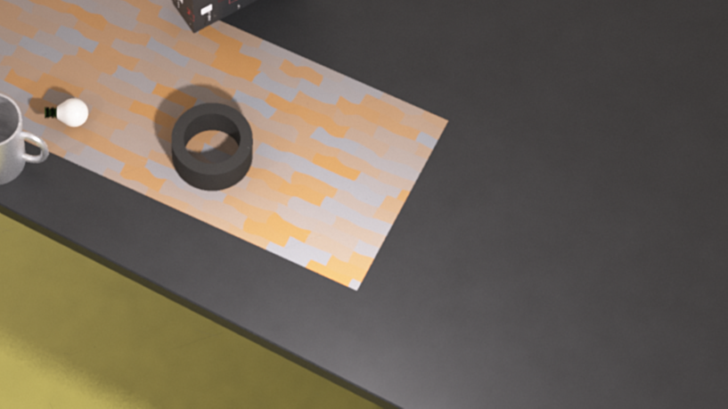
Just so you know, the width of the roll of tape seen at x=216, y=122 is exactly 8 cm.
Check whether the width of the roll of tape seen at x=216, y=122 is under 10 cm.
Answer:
Yes
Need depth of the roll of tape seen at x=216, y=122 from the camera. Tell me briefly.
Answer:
Measured from the camera, the roll of tape seen at x=216, y=122 is 348 cm away.
